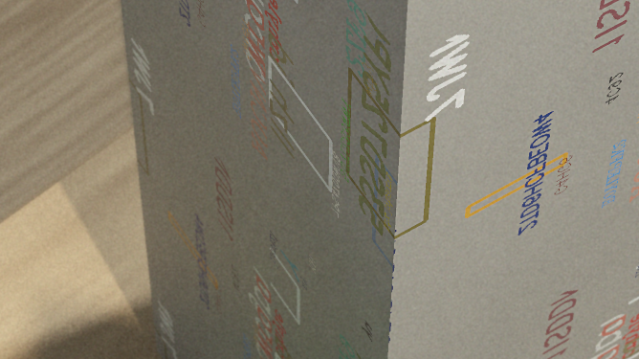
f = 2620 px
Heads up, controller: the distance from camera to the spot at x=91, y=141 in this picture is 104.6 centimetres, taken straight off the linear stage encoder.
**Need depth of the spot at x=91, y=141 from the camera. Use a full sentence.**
The spot at x=91, y=141 has a depth from the camera of 104.6 centimetres.

